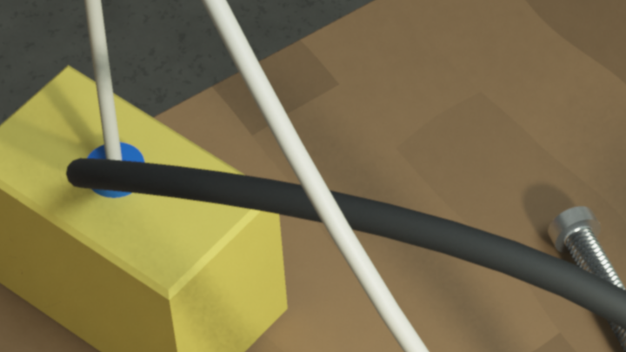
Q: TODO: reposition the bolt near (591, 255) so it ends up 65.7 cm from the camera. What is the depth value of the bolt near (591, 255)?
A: ~86.6 cm
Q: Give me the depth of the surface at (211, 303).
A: ~82 cm
